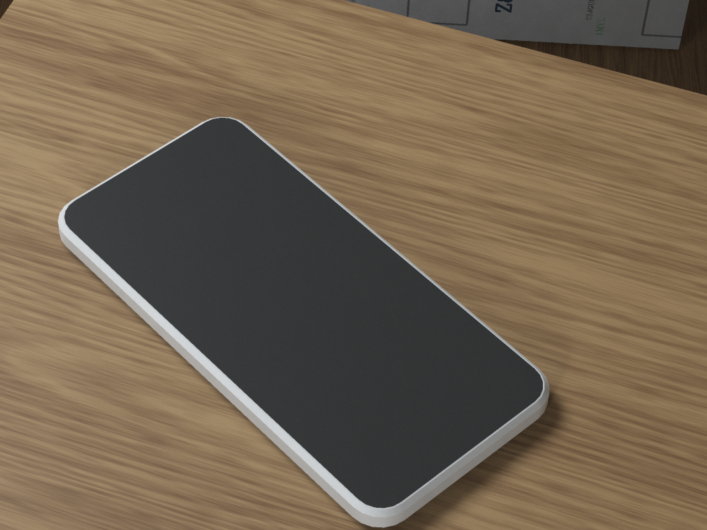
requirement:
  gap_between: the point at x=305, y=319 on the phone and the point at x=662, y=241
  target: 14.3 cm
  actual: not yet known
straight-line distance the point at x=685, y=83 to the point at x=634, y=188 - 222.3 cm.
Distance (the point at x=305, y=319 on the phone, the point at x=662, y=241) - 11.8 cm.
